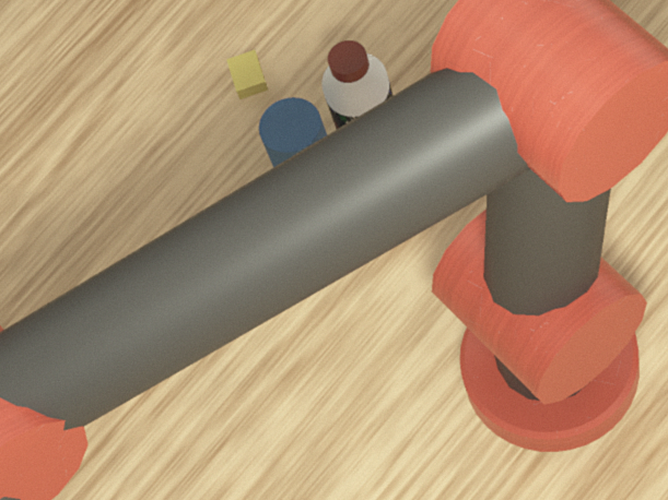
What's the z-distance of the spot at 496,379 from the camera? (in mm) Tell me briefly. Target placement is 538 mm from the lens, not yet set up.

About 1298 mm from the camera.

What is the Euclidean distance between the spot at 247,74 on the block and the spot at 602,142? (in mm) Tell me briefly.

Roughly 556 mm.

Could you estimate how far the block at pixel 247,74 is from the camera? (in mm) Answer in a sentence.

Its depth is about 1477 mm.

